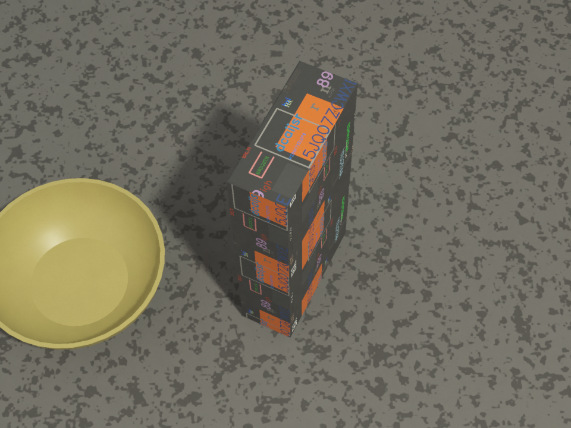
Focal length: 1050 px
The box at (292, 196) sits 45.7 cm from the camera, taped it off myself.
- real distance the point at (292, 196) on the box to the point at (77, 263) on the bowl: 19.6 cm.
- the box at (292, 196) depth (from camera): 45.7 cm.
